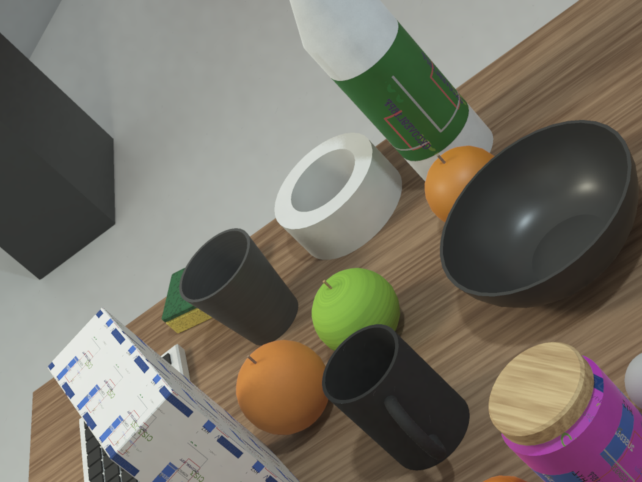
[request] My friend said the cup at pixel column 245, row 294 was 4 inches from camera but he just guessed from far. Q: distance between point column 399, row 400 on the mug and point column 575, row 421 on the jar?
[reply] 8 inches
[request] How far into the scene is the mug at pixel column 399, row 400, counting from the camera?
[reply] 42 inches
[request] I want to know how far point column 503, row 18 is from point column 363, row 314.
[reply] 67 inches
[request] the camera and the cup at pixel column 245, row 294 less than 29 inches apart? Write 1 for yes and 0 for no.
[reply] 0
